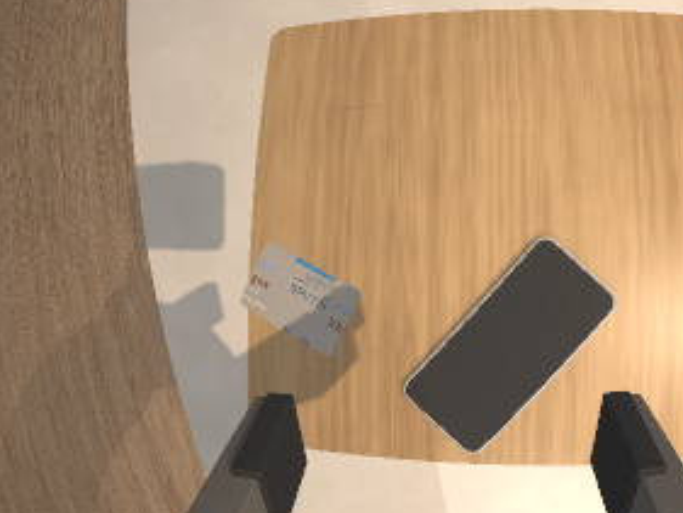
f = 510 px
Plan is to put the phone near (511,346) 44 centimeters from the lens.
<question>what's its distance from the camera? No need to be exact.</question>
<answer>The distance between the lens and the phone near (511,346) is 32 centimeters.</answer>
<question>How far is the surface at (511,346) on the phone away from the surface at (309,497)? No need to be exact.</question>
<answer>In the real scene, the surface at (511,346) on the phone and the surface at (309,497) are separated by 20 centimeters, point to point.</answer>
